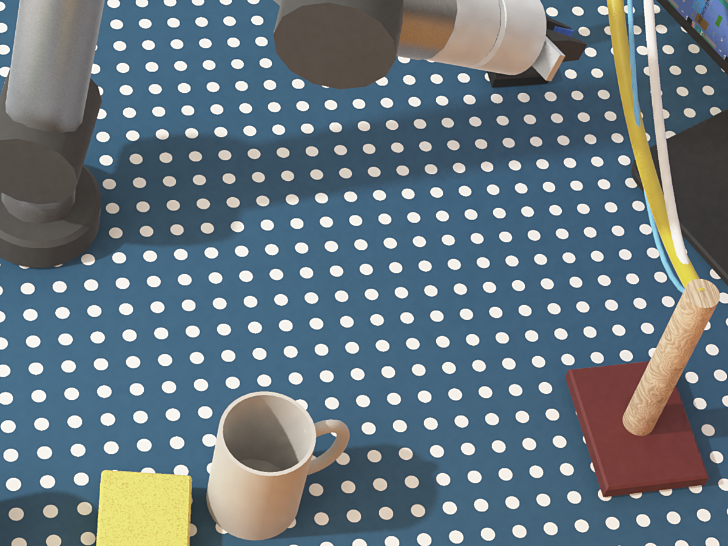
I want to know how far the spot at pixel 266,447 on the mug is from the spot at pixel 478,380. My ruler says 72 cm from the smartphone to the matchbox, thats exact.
Straight line: 20 cm.
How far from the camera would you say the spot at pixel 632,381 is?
Its depth is about 169 cm.
